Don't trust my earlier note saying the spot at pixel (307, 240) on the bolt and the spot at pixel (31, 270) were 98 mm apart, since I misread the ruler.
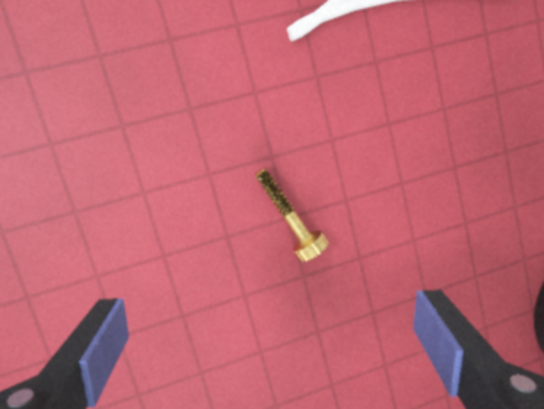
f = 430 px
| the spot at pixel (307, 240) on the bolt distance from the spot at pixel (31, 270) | 145 mm |
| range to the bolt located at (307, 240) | 235 mm |
